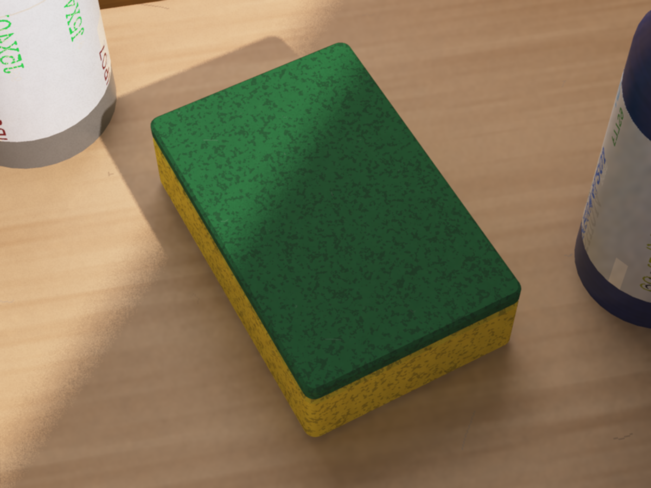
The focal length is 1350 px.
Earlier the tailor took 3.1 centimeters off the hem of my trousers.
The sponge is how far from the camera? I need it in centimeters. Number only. 39.8
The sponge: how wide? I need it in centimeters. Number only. 7.5
